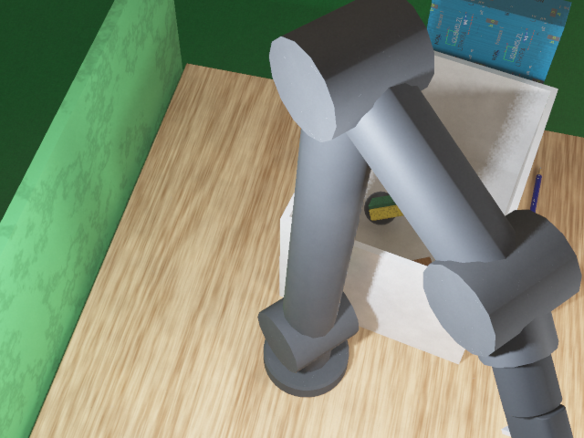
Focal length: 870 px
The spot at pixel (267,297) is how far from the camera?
Looks like 139.2 cm.
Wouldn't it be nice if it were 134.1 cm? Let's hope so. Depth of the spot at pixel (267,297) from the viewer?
Close to 139.2 cm.
